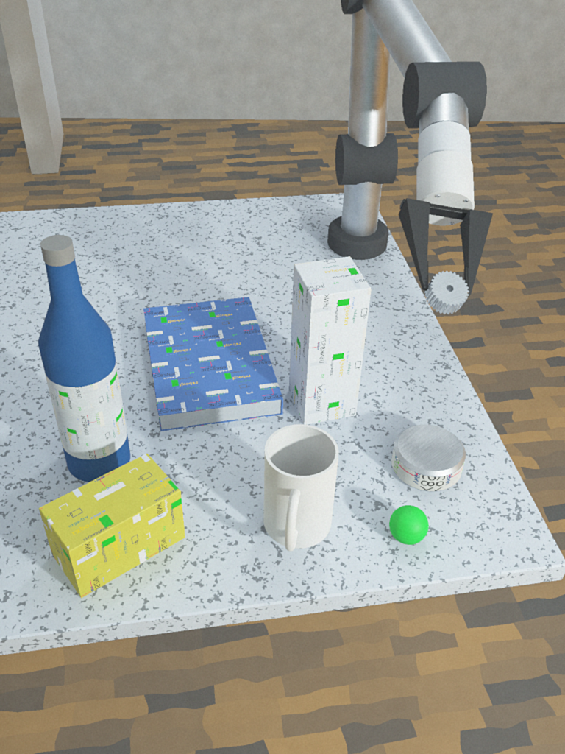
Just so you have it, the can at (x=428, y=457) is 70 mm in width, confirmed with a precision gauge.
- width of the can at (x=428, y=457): 70 mm
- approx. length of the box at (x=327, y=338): 178 mm
